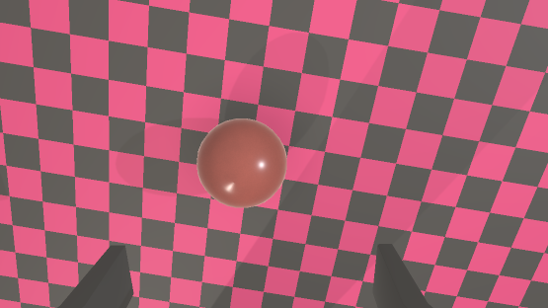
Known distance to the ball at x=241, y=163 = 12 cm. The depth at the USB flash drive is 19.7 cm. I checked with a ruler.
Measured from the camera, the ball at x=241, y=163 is 12 cm away.
